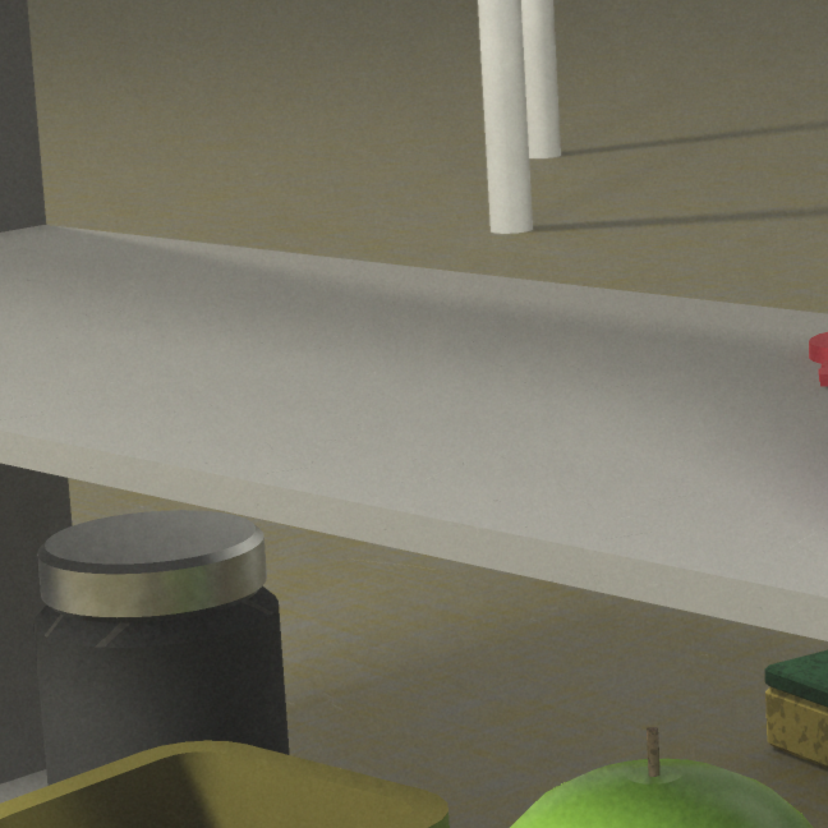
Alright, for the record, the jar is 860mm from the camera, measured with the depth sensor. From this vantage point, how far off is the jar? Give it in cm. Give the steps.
Depth ~ 86.0 cm, as given
So the depth is 86.0 cm.
